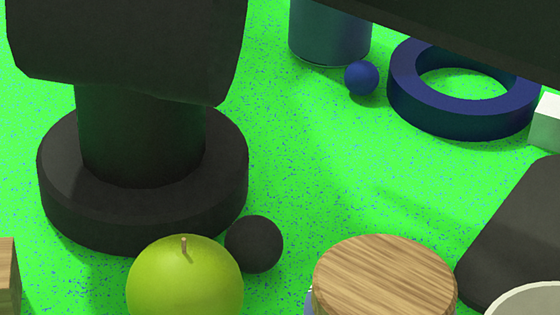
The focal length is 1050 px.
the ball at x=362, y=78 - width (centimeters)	3
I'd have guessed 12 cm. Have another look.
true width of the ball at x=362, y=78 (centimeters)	3
